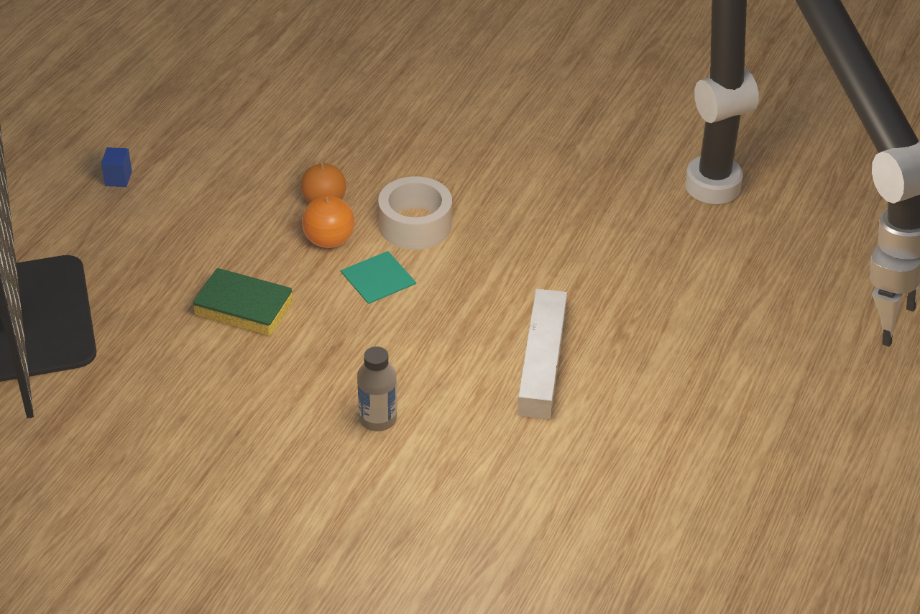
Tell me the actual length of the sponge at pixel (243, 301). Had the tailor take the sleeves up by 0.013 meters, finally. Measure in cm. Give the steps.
Depth ~ 227.7 cm
Endpoints: (201, 289), (285, 313)
Size in the image = sqrt((285 - 201)**2 + (313 - 289)**2) = 87 px
Focal length ~ 1690 px
Physical size = depth * size in the image / focal length = 227.7 * 87 / 1690 = 11.7 cm
